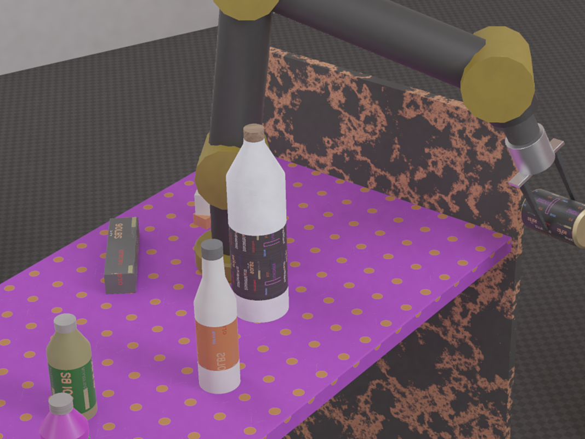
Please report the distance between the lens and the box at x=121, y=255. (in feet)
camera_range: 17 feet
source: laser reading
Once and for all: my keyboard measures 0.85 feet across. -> 17 feet
